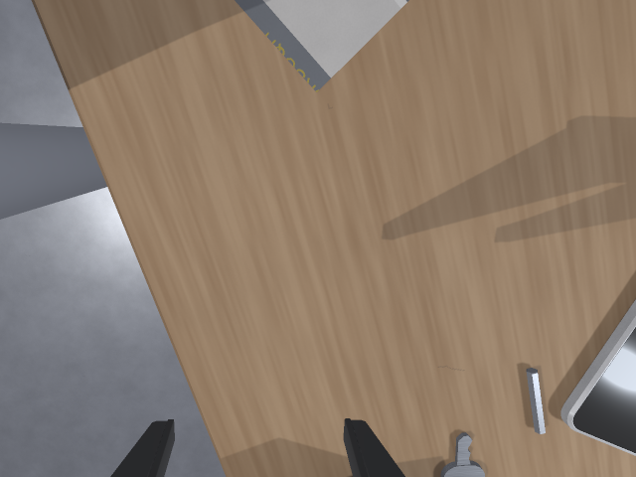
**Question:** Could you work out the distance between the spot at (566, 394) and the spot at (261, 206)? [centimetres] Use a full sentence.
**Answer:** The distance from the spot at (566, 394) to the spot at (261, 206) is 19.4cm.

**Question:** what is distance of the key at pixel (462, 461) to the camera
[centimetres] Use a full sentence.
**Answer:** Measured from the camera, the key at pixel (462, 461) is 23.7cm away.

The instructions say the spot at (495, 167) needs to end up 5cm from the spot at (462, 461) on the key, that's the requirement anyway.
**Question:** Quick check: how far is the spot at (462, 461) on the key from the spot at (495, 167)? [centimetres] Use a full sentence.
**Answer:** The 3D distance between the spot at (462, 461) on the key and the spot at (495, 167) comes to 16cm.

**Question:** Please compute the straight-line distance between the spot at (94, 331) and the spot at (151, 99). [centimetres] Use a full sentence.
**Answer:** As the crow flies, the spot at (94, 331) to the spot at (151, 99) is 80cm.

